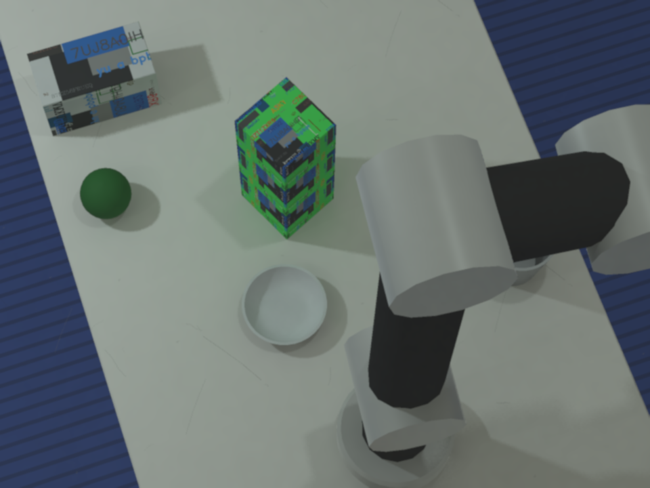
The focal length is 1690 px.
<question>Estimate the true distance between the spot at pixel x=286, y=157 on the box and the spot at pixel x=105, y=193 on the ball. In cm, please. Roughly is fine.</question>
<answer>24 centimetres</answer>
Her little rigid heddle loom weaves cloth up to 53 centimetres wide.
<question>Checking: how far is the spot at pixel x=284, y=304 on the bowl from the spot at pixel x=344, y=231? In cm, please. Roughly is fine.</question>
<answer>11 centimetres</answer>
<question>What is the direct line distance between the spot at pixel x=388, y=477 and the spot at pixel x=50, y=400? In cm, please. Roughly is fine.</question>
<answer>85 centimetres</answer>
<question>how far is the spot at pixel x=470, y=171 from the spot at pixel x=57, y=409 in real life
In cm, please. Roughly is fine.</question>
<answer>138 centimetres</answer>
